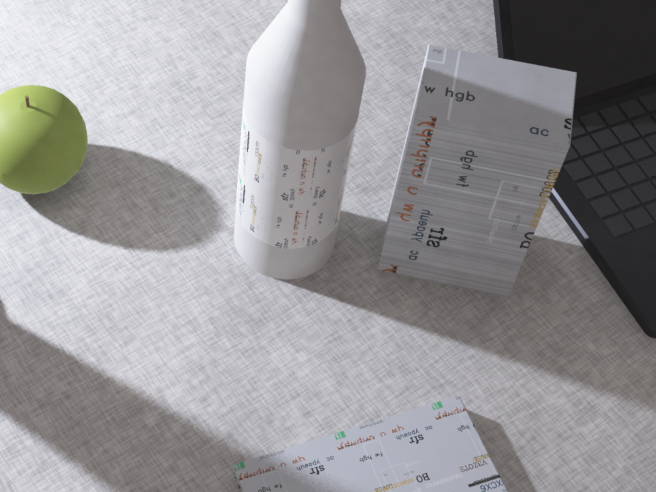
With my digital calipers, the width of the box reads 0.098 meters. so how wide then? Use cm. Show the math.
Actual size = 9.8 cm (given)
So the width is 9.8 cm.
